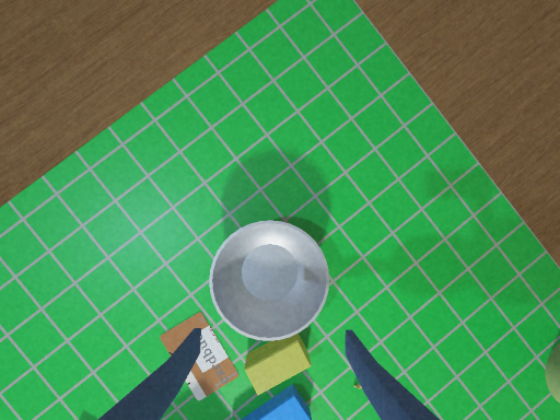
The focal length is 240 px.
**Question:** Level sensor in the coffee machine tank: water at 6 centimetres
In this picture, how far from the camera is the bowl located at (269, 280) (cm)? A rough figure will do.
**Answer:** 27 centimetres

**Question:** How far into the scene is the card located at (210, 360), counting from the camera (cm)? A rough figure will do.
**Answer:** 27 centimetres

